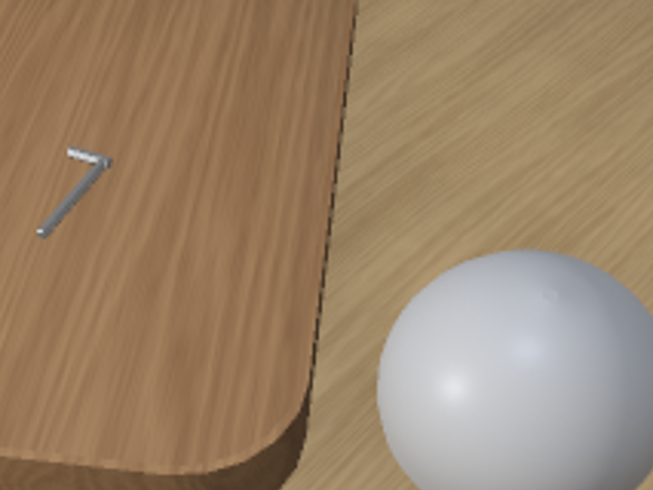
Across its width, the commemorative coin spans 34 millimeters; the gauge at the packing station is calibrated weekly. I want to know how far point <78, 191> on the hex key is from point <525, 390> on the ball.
Estimated: 179 millimeters.

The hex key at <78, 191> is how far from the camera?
It's 321 millimeters away.

